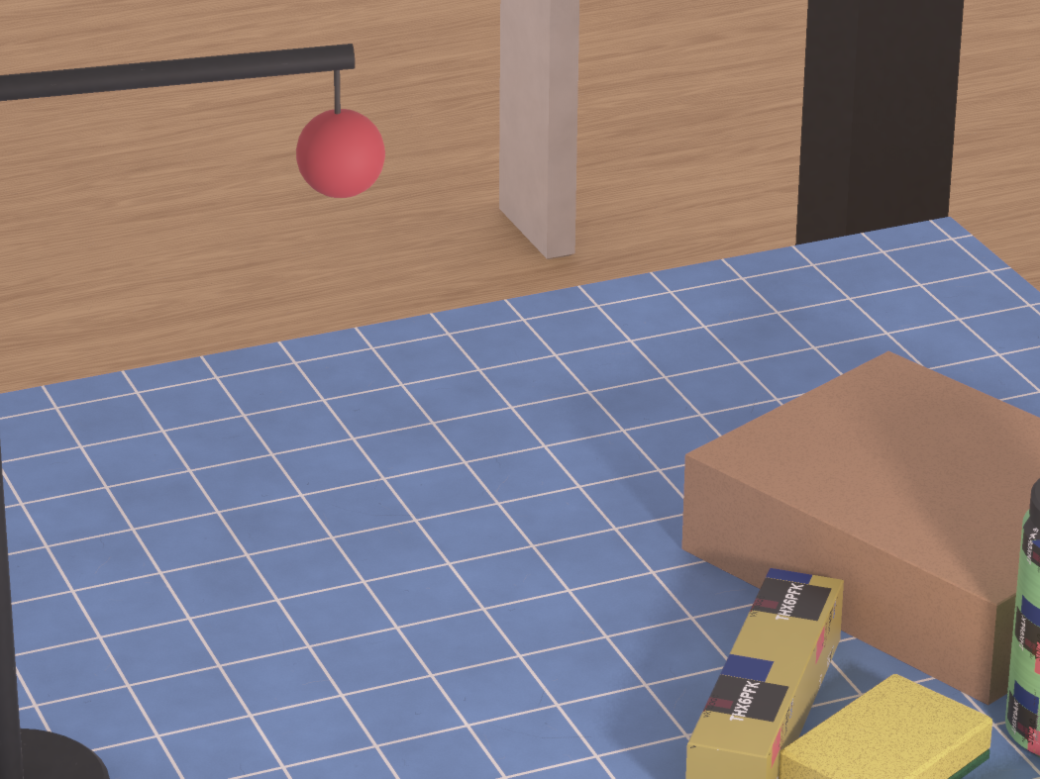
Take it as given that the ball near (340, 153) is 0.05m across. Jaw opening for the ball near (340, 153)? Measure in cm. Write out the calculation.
Actual span = 5.0 cm (from the question)
No estimate is needed, so the answer is 5.0 cm.
